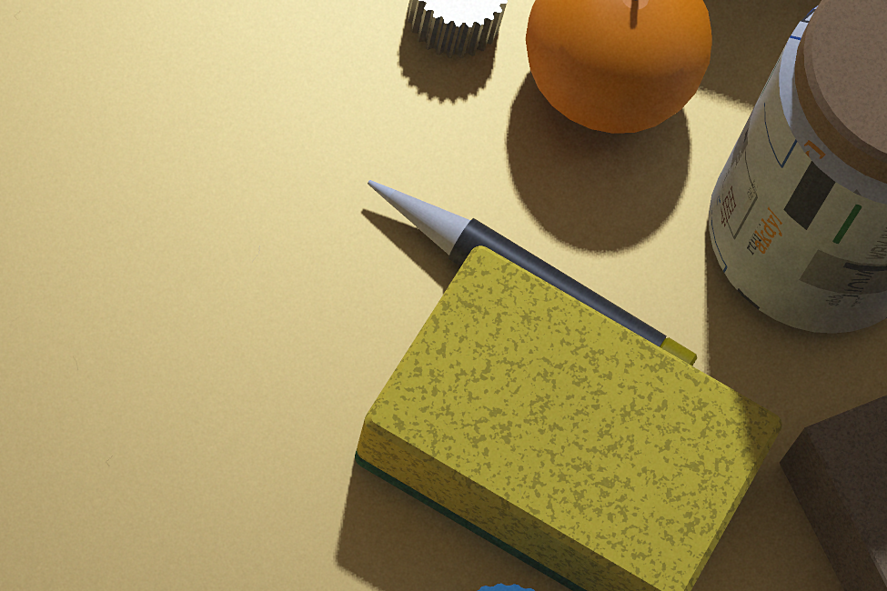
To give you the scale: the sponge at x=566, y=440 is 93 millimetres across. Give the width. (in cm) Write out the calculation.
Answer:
Physical size ≈ 9.3 cm (as stated)
So the width is 9.3 cm.
